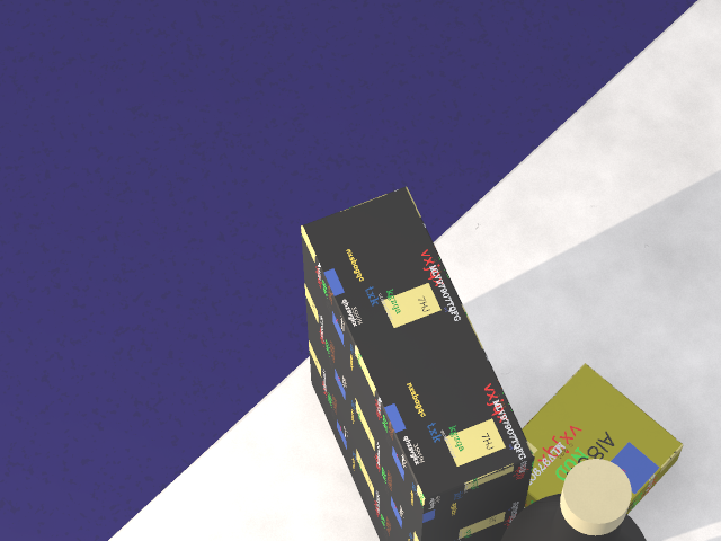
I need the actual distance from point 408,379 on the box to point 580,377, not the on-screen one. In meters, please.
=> 0.23 m
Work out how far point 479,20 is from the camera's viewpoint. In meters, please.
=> 2.165 m
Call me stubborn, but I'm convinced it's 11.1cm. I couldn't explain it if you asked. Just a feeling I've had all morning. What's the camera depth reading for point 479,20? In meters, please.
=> 2.165 m
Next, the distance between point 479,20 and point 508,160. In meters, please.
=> 0.159 m
